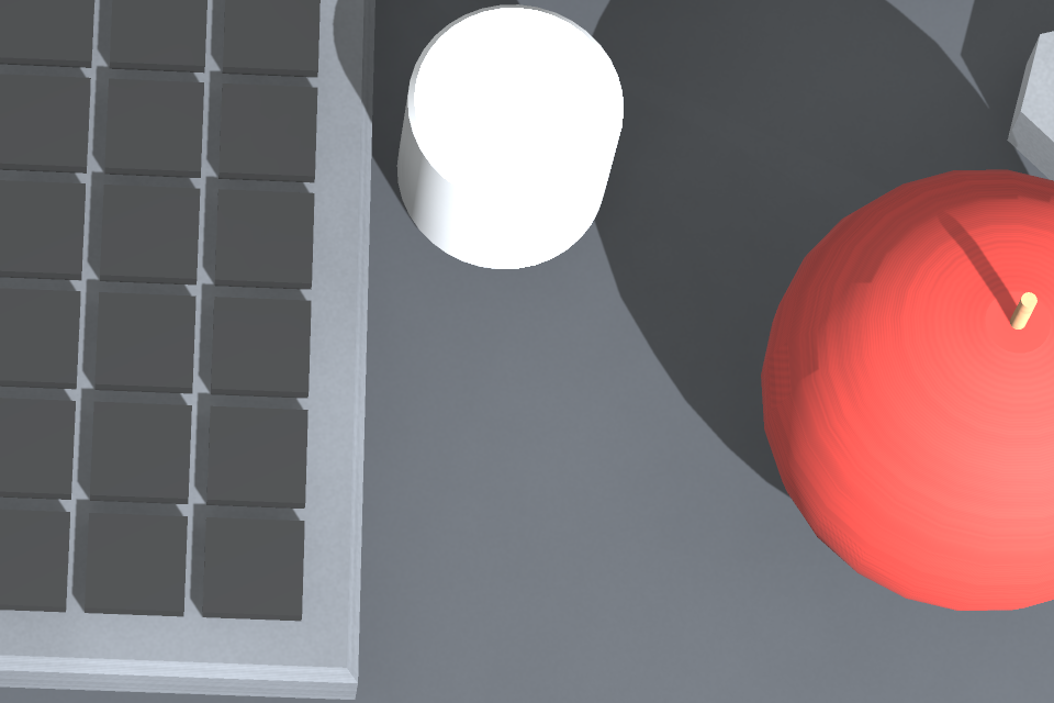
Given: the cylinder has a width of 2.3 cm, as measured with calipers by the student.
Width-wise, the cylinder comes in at 2.3 cm.
